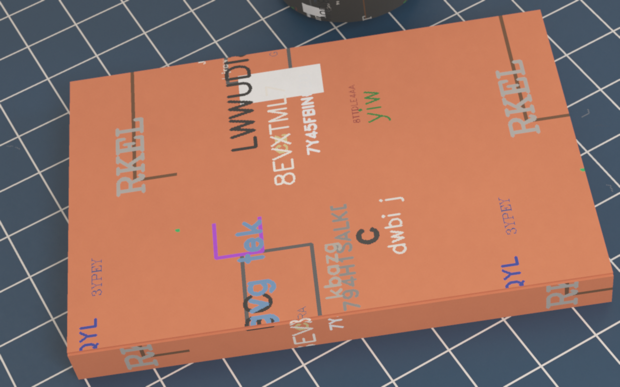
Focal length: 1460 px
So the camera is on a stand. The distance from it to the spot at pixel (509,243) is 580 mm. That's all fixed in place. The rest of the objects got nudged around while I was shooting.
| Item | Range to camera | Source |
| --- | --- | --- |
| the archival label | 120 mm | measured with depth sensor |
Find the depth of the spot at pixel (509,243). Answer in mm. 580 mm.
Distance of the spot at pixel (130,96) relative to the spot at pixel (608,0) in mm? 226 mm.
